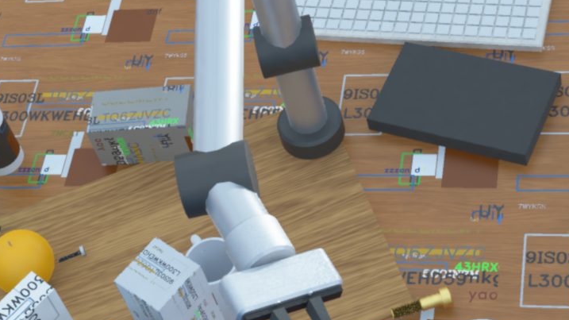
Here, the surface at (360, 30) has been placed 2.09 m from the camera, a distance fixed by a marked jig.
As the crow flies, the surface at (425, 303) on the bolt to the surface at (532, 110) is 0.31 m.
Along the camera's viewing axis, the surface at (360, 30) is 2.09 m out.
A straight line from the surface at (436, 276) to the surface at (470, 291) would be 0.05 m long.
